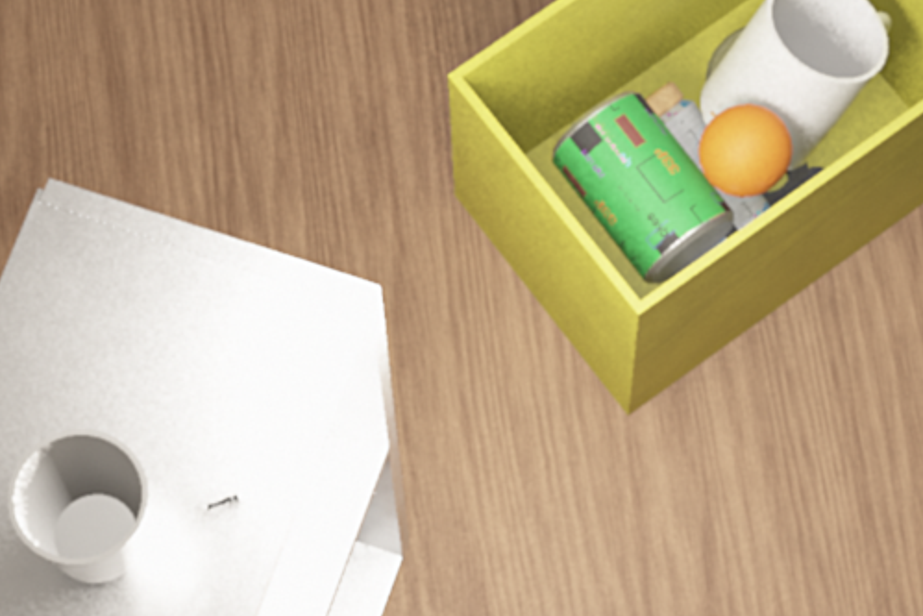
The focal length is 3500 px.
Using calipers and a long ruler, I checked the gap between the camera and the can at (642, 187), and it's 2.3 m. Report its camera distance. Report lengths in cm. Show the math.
Distance: about 230.0 cm (as stated)
So the depth is 230.0 cm.
